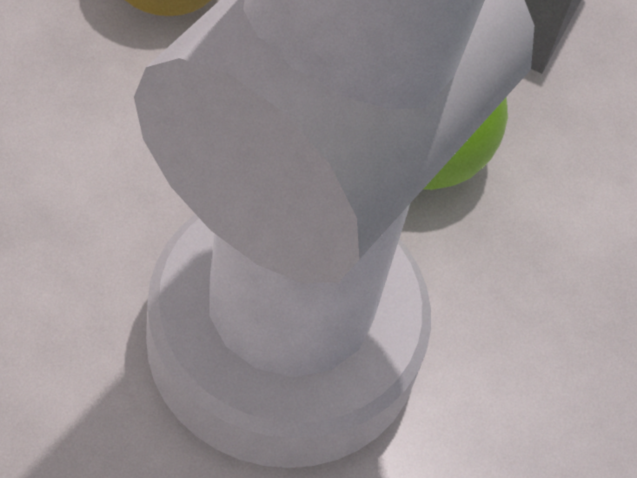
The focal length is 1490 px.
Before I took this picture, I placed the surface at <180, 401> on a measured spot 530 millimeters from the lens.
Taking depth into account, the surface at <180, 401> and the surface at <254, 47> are 186 millimeters apart.
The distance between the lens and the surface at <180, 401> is 530 millimeters.
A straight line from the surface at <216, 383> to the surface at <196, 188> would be 110 millimeters long.
